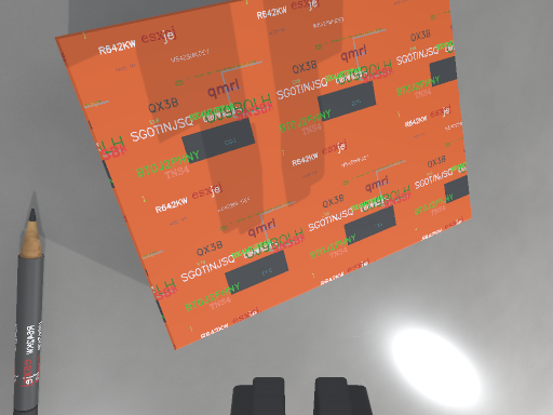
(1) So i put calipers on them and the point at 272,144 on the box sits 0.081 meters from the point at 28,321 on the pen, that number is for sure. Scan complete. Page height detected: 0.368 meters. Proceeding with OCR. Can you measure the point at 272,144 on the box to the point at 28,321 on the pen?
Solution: 0.081 meters.
